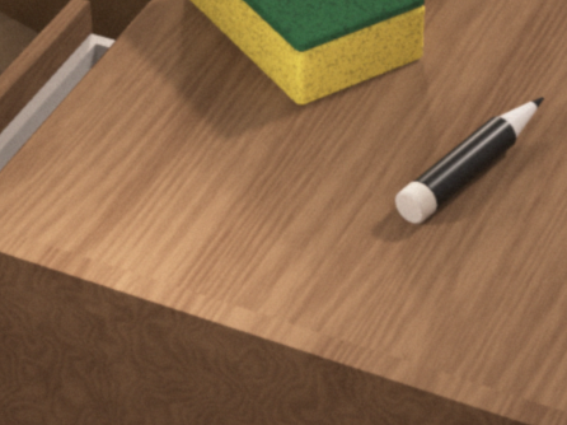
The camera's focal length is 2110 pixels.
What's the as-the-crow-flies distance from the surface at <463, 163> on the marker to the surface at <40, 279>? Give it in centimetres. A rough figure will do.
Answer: 20 cm
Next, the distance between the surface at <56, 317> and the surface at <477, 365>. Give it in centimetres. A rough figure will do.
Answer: 19 cm
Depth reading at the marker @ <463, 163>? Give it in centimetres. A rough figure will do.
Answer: 95 cm
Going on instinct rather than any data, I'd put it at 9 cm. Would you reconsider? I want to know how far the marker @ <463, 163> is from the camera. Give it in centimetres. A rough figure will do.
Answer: 95 cm
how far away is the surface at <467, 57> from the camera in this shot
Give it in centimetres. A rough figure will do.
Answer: 103 cm
